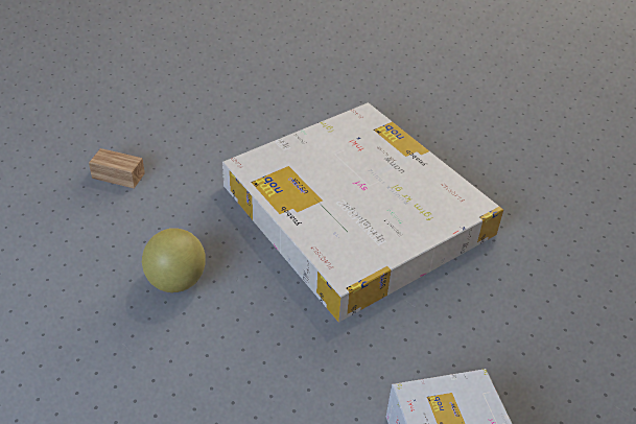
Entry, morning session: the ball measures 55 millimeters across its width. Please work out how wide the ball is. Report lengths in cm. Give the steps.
Actual size ≈ 5.5 cm (as stated)
There's nothing to calculate: the width is 5.5 cm.
